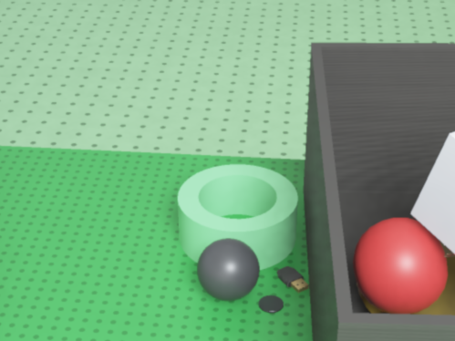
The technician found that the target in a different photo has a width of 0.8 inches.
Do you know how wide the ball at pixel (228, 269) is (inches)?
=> approx. 2.2 inches
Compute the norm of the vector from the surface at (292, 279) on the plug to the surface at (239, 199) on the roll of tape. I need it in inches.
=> approx. 4.9 inches
